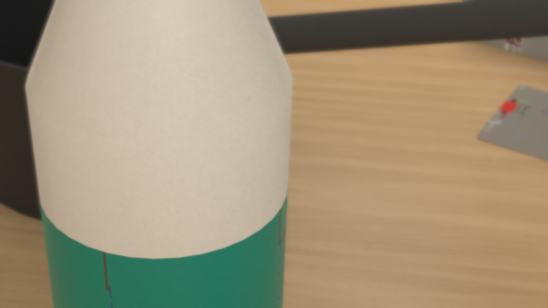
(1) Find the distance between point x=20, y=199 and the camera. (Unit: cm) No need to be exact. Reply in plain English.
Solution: The distance from the camera to point x=20, y=199 is 52 cm.
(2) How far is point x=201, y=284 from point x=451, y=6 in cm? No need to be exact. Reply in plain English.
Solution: As the crow flies, point x=201, y=284 to point x=451, y=6 is 28 cm.
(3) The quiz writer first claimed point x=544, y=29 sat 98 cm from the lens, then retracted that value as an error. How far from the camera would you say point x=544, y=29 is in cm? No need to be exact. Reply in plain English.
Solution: The depth of point x=544, y=29 is 49 cm.
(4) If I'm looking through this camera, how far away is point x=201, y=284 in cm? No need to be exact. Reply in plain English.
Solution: In camera coordinates, point x=201, y=284 has a depth of 27 cm.
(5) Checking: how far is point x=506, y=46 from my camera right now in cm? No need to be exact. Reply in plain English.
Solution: Point x=506, y=46 has a depth from the camera of 71 cm.
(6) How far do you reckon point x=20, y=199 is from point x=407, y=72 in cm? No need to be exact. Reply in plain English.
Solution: Straight-line distance, point x=20, y=199 to point x=407, y=72: 30 cm.
